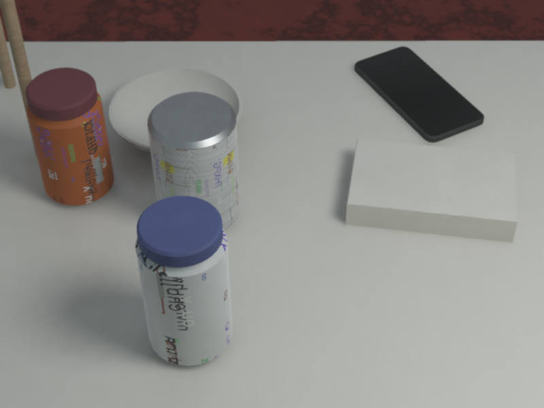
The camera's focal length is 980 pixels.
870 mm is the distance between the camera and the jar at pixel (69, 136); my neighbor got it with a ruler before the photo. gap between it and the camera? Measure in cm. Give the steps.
Depth = 87.0 cm (from the question)
There's nothing to calculate: the depth is 87.0 cm.
